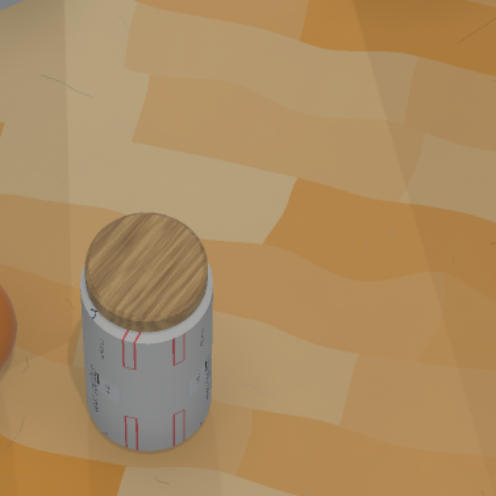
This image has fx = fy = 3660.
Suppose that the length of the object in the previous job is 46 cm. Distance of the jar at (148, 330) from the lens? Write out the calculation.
Physical size ≈ 6.0 cm
Edge pixels: (83, 331), (211, 331)
Size in pixels = 211 - 83 = 128 px
Distance = focal length · physical size / size in pixels = 3660 · 6.0 / 128 = 171.6 cm
